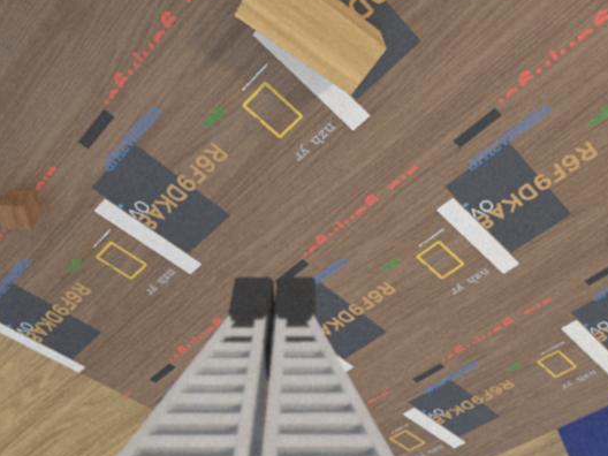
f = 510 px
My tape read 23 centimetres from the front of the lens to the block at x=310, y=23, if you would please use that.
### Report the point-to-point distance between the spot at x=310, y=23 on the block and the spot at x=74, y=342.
31 centimetres

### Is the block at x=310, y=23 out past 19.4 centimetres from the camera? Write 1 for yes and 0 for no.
1

